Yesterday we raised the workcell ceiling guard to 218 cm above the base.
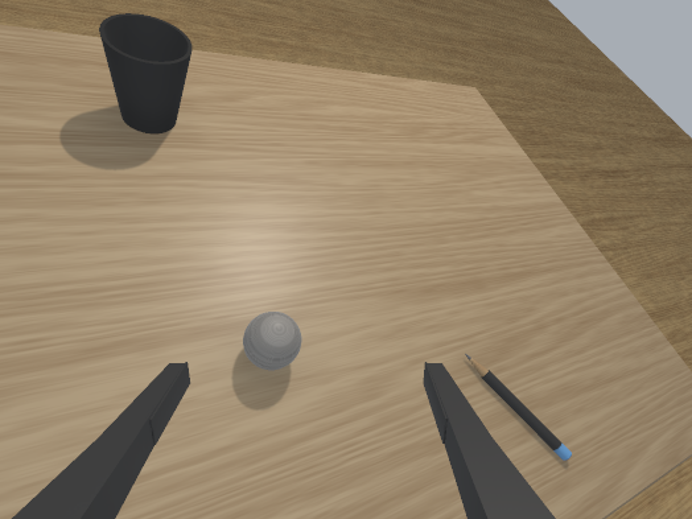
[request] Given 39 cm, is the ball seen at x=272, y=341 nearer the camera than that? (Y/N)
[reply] Y
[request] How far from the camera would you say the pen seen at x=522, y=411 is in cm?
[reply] ~34 cm
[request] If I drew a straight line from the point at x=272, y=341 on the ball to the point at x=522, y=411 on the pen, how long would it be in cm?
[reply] ~22 cm
